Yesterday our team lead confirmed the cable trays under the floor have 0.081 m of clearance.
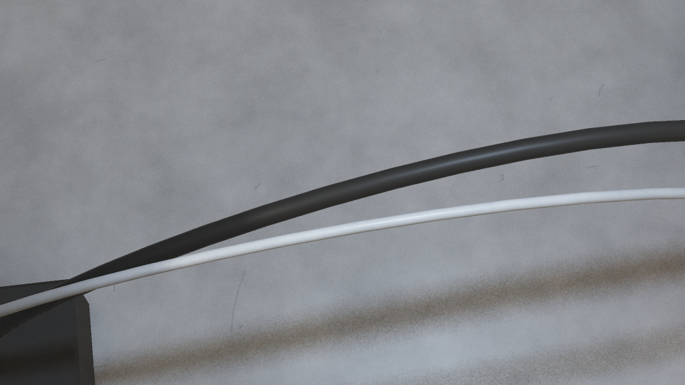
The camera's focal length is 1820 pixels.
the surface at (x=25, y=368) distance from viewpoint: 0.962 m
